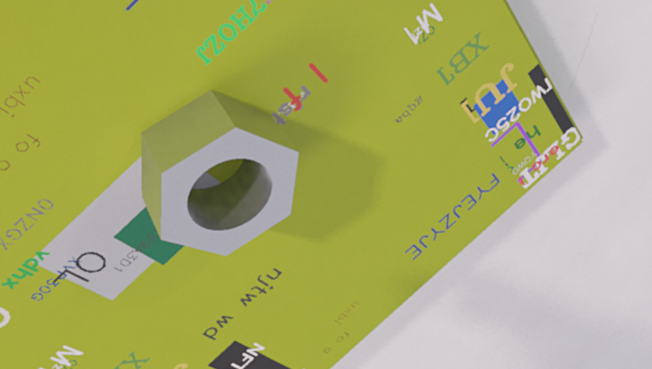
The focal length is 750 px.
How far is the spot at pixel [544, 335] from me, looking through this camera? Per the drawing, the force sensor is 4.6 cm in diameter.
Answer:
28.6 cm
